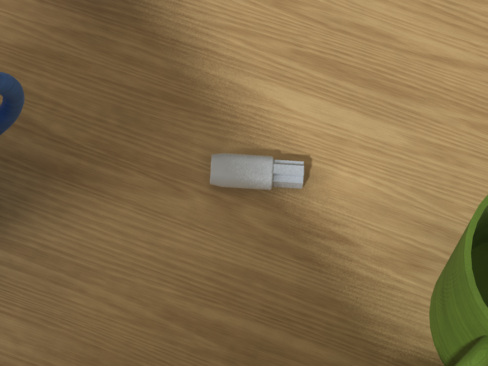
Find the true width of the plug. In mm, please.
About 16 millimeters.
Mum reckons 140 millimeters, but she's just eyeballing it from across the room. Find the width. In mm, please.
About 16 millimeters.
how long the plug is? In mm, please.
About 45 millimeters.
